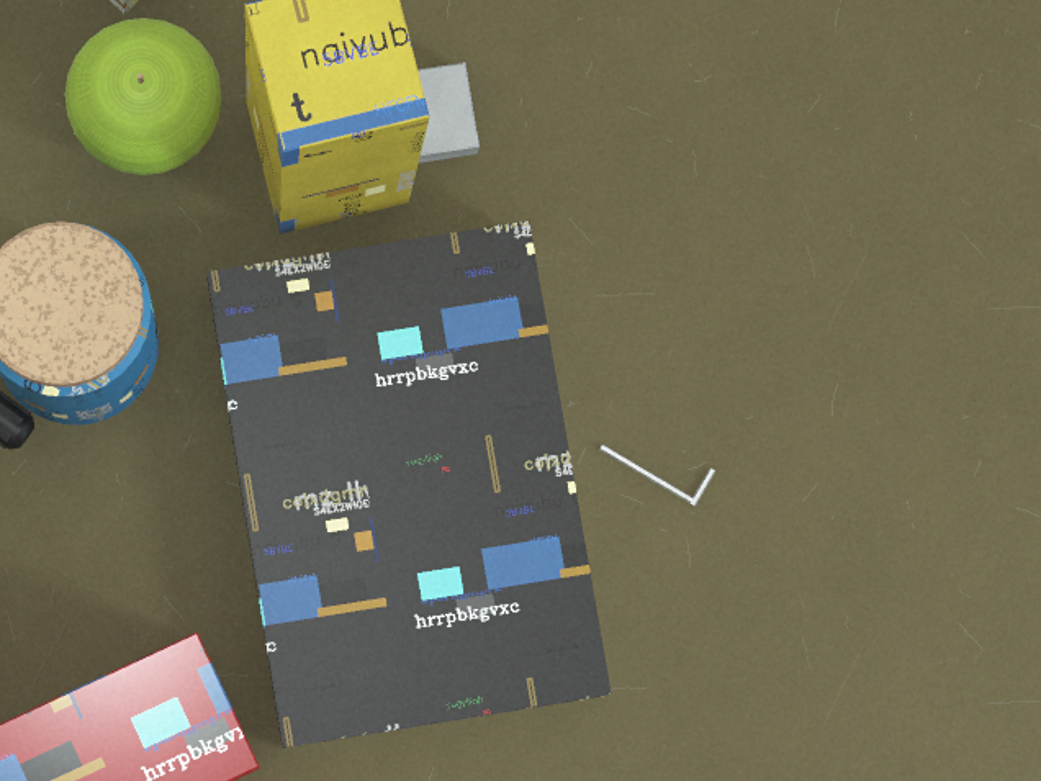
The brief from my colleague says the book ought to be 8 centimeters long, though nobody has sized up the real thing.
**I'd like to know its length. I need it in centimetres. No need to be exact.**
22

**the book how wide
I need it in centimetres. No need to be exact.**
15

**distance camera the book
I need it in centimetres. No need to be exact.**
150

